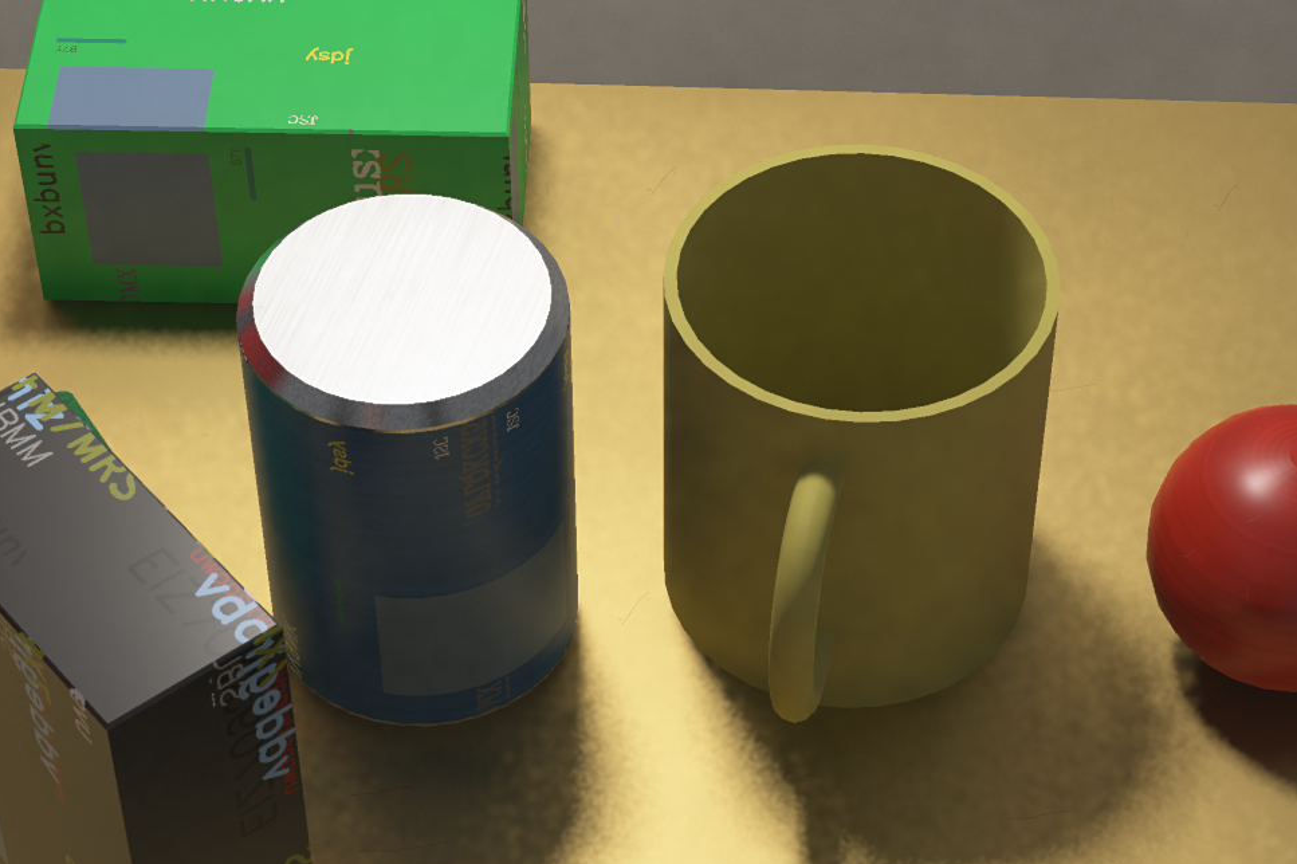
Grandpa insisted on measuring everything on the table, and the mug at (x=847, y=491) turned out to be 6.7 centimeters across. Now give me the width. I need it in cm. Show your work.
Real size = 6.7 cm (from the question)
Answer: 6.7 cm
